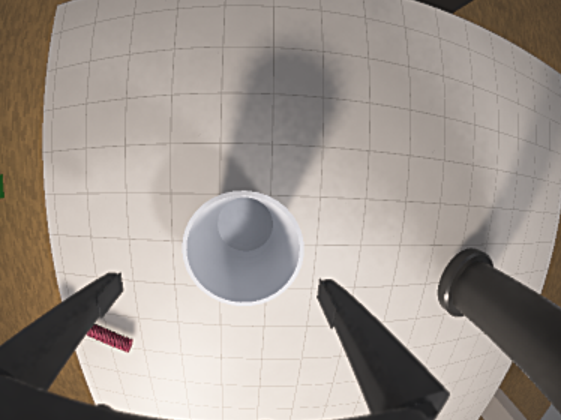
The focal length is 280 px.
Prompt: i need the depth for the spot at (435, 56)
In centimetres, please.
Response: Around 26.1 cm.

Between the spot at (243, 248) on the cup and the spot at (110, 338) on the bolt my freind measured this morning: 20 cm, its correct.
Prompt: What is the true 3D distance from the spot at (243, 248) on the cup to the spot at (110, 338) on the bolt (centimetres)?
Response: 20 cm.

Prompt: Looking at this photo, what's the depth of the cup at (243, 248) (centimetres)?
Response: Around 28.4 cm.

